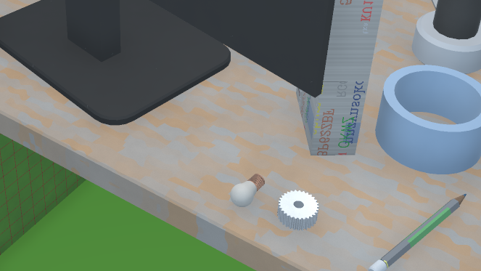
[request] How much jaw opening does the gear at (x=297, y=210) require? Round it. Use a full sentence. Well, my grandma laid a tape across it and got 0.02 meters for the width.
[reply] The true width of the gear at (x=297, y=210) is 0.02 meters.
